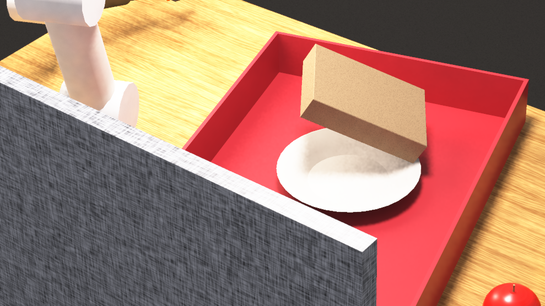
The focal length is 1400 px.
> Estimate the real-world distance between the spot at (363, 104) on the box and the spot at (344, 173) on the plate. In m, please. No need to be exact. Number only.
0.1
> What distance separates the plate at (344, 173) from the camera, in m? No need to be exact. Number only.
2
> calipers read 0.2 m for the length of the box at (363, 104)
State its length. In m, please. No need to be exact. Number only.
0.2
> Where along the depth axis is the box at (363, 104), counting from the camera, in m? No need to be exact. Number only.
2.1
